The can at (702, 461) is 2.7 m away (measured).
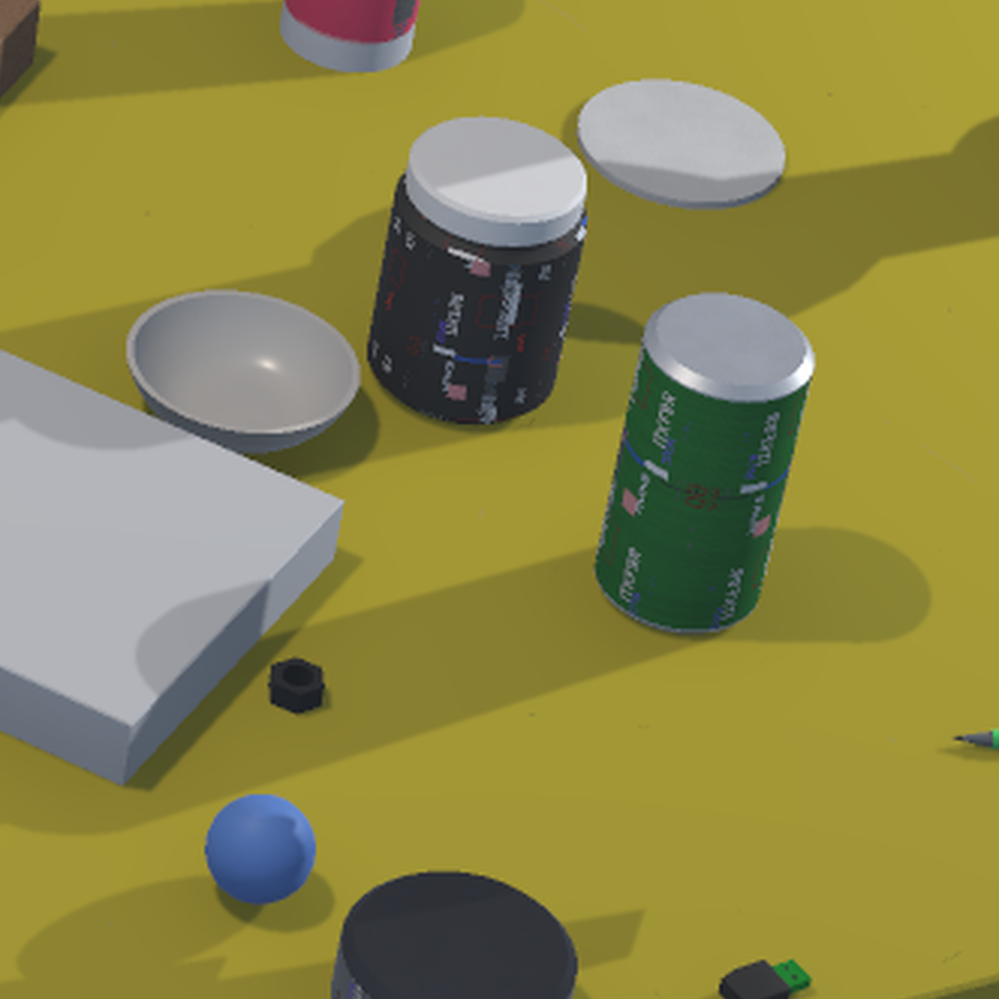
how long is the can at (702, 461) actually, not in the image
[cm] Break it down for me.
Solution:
Distance from the camera ≈ 270.0 cm (your figure)
Edge pixels: (663, 626), (741, 298)
Size in the image = √((741 - 663)² + (626 - 298)²) = 337 px
Focal length ≈ 6210 px
True size = distance from the camera × size in the image / focal length = 270.0 × 337 / 6210 = 14.7 cm
